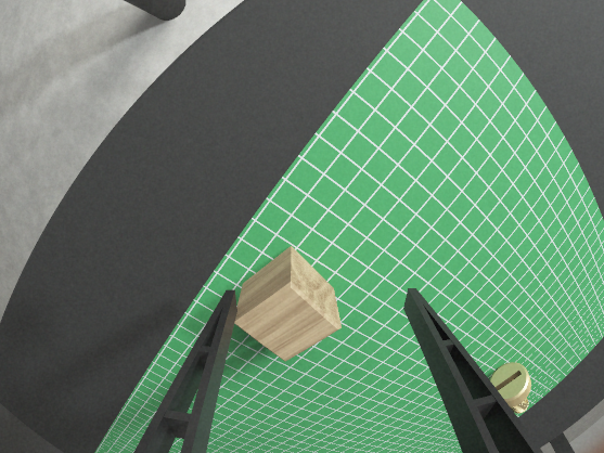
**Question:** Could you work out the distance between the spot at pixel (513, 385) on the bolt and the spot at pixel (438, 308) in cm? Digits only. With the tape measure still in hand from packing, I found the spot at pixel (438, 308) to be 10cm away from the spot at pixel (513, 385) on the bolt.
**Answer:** 10

